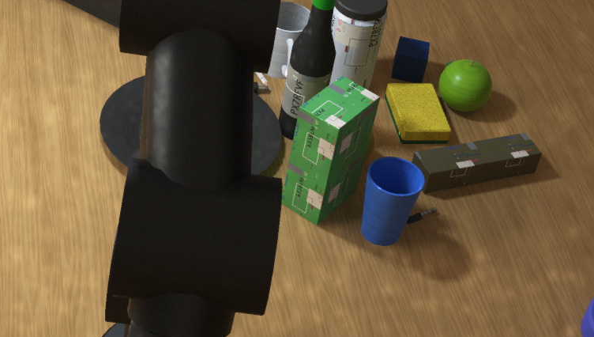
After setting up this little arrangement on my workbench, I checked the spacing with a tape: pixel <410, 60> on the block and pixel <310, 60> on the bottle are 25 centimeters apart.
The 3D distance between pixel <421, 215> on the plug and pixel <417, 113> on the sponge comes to 19 centimeters.
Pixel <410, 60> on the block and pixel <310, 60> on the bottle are 25 centimeters apart.
